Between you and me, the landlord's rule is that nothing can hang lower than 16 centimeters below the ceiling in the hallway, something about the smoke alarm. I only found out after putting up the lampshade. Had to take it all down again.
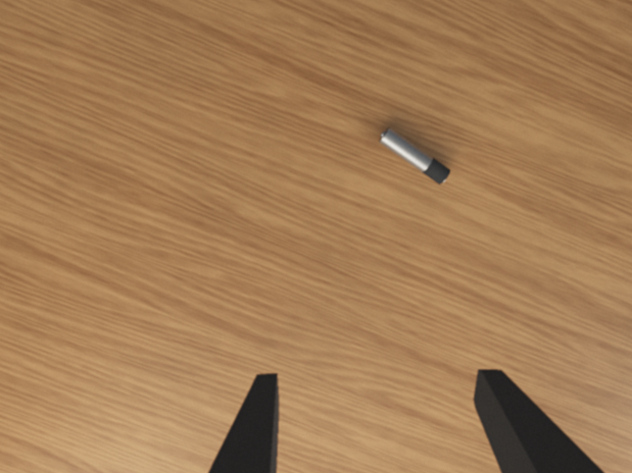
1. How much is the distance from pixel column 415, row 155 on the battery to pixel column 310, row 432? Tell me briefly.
~19.3 centimeters
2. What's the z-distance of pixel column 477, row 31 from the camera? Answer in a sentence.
The depth is 27.8 centimeters.
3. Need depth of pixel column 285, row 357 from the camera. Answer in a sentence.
That's 31.7 centimeters.
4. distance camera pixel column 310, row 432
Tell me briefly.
Around 32.8 centimeters.
